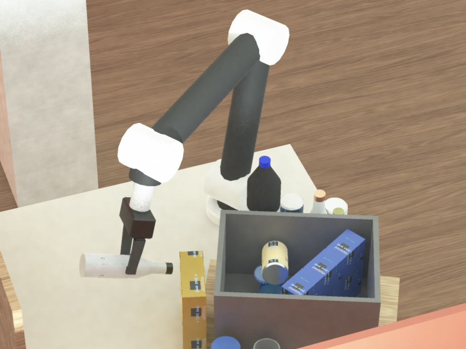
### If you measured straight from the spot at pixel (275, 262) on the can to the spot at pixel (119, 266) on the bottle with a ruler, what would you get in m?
It comes to 0.39 metres.

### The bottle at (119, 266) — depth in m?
Around 3.87 metres.

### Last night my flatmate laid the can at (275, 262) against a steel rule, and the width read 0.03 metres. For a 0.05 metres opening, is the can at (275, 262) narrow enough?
yes

